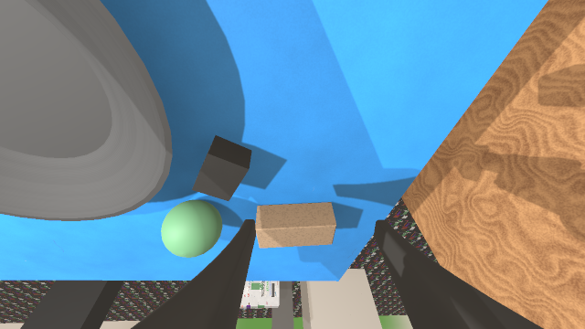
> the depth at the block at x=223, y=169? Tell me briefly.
The block at x=223, y=169 is at a depth of 12 cm.
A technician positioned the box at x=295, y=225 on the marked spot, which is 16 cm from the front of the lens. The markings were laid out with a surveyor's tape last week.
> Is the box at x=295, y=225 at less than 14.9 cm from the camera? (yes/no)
No.
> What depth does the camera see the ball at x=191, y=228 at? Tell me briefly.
The camera is separated from the ball at x=191, y=228 by 13.8 cm.
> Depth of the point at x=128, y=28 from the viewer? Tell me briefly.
The range from the camera to the point at x=128, y=28 is 9.1 cm.
